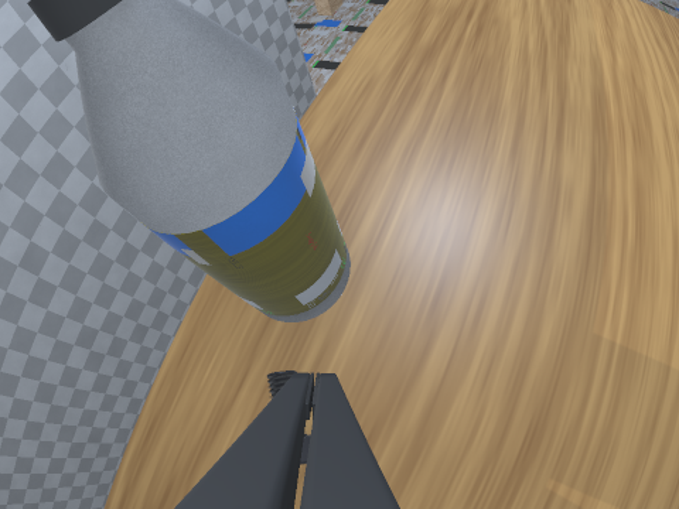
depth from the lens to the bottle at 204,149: 78 mm.
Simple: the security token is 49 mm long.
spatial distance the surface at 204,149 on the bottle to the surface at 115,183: 28 mm.
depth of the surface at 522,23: 276 mm.
